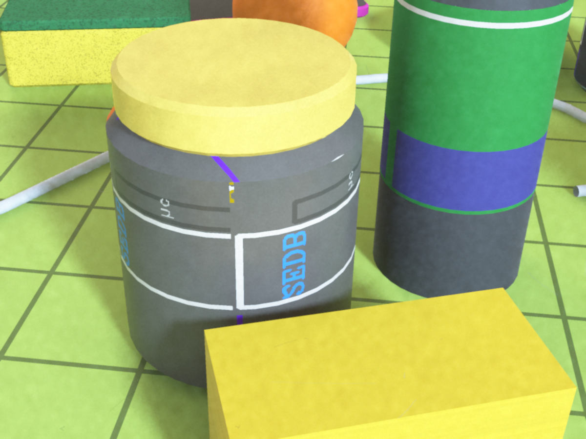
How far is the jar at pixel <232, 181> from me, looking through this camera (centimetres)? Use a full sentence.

Relative to the camera, the jar at pixel <232, 181> sits at a depth of 22.8 cm.

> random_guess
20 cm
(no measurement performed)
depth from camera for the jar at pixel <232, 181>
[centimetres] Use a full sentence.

Relative to the camera, the jar at pixel <232, 181> sits at a depth of 22.8 cm.

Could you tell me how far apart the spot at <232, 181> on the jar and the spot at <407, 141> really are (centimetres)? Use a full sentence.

As the crow flies, the spot at <232, 181> on the jar to the spot at <407, 141> is 9.1 cm.

